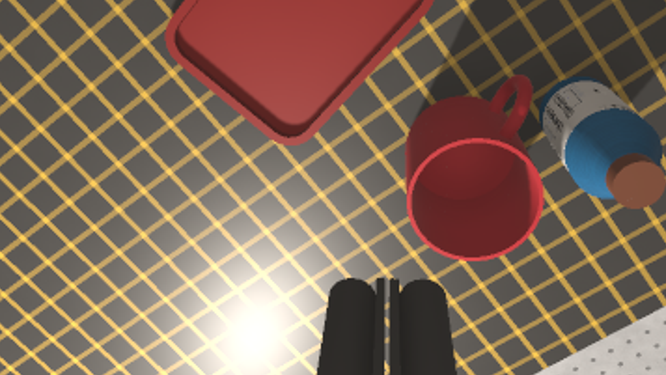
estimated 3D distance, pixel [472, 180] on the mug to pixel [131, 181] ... 11 in.
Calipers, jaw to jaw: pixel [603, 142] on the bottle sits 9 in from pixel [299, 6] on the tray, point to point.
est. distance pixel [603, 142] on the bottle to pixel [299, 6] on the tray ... 9 in.
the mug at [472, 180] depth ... 19 in.
